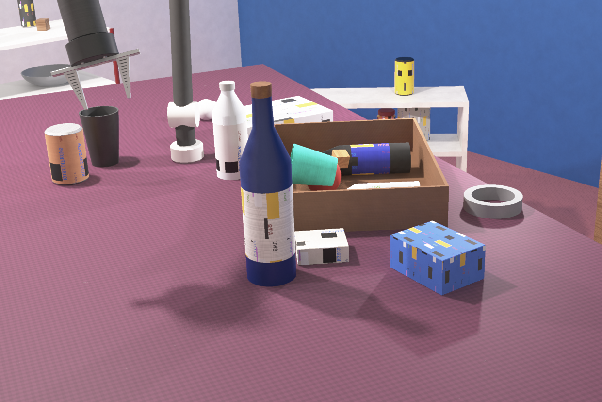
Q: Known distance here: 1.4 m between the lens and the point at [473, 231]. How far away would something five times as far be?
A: 7 m.
